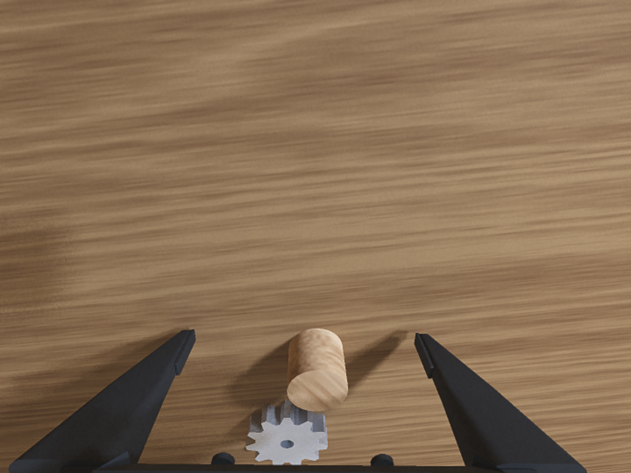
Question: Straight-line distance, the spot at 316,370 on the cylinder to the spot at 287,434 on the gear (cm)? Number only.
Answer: 5.8

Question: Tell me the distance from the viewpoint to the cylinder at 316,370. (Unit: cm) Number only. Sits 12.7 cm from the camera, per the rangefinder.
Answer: 12.7

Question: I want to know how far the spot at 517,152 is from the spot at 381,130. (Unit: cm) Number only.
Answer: 4.5

